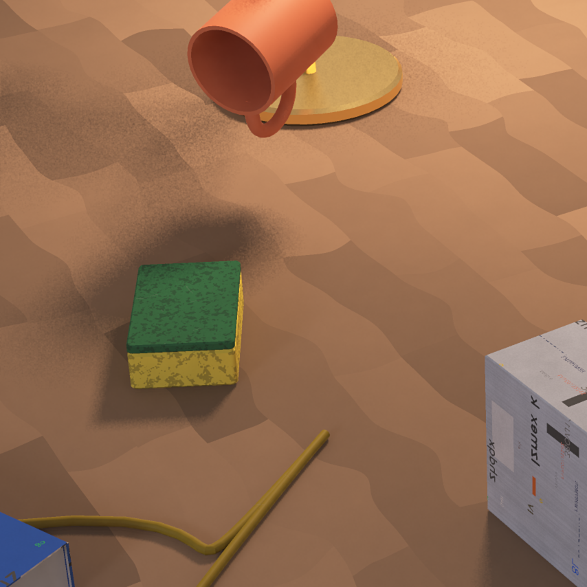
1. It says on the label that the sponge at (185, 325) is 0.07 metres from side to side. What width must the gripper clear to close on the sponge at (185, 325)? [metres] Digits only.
0.07
